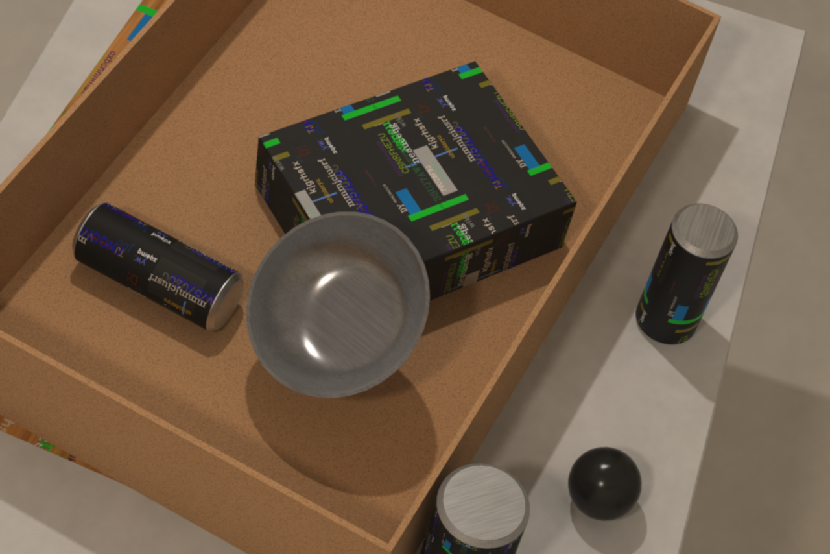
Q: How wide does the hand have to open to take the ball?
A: Approx. 0.06 m
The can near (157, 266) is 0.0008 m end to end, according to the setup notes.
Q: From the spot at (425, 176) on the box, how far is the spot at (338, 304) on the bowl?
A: Approx. 0.15 m
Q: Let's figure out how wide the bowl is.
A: Approx. 0.15 m
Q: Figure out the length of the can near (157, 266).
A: It looks closer to 0.14 m, so I'd double-check that 0.0008 m.
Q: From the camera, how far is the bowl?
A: Approx. 1.37 m
